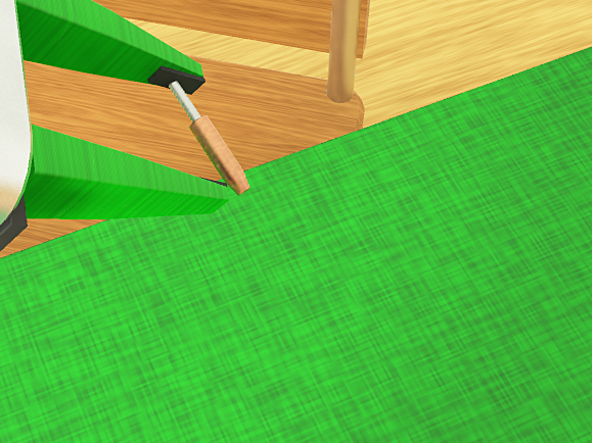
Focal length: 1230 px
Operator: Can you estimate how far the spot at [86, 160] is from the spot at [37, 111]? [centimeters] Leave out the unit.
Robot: 89.6
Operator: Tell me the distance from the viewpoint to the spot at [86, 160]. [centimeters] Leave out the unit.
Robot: 39.7
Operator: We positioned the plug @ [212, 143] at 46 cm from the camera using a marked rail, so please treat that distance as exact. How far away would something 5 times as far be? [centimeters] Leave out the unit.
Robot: 230
